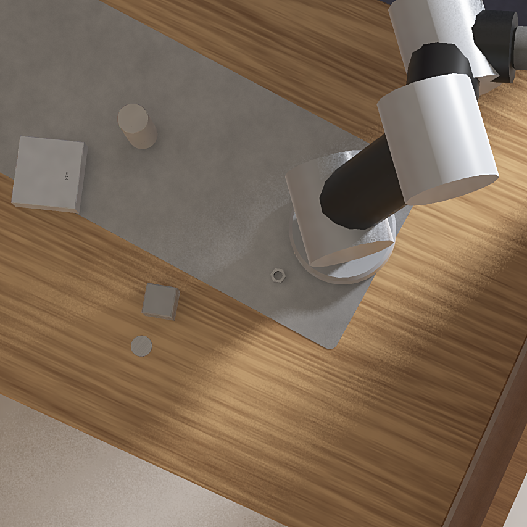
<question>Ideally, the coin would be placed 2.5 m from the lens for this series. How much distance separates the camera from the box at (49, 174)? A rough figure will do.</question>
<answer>Estimated at 2.2 m.</answer>
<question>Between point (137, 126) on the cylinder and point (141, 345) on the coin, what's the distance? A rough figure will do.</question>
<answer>I'd say 0.3 m.</answer>
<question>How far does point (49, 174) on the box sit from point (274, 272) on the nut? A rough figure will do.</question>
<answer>I get 0.3 m.</answer>
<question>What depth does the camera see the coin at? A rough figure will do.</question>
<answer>Roughly 2.2 m.</answer>
